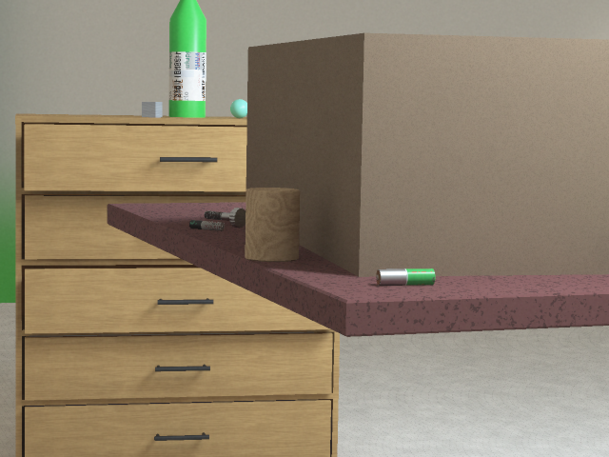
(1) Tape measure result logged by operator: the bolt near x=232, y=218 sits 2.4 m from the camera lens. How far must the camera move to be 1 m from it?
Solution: 1.4 m
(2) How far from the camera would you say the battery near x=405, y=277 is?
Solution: 1.74 m
